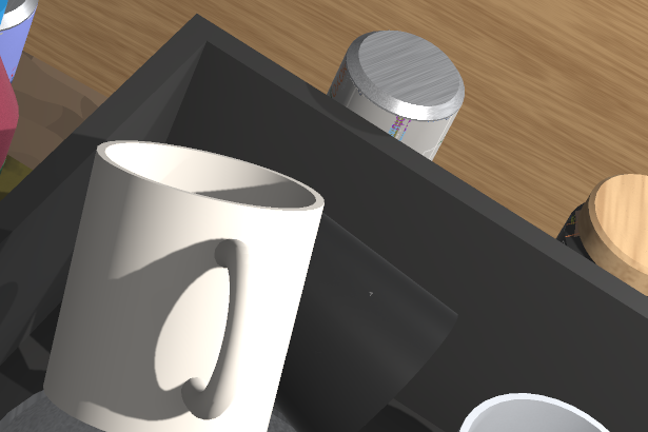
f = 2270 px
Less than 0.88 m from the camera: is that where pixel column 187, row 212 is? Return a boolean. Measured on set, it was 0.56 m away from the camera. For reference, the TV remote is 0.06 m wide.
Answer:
True
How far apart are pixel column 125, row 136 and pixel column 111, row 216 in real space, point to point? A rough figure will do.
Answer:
0.1 m
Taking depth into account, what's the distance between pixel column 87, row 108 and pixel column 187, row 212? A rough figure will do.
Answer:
0.24 m
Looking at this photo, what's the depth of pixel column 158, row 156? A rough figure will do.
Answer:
0.61 m
